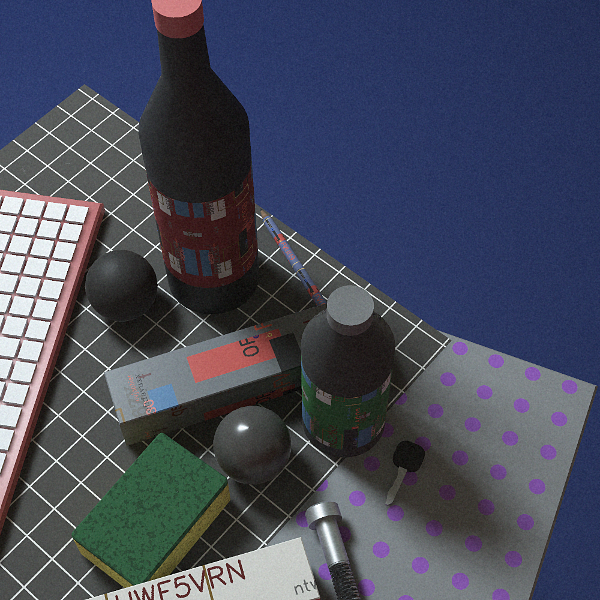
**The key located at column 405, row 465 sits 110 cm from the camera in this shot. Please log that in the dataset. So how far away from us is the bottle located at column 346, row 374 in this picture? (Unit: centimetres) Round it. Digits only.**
97

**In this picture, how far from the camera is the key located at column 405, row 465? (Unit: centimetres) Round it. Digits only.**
110

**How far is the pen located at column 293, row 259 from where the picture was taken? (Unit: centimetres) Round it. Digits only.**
122

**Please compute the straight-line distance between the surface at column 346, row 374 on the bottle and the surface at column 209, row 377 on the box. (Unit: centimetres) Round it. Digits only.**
18

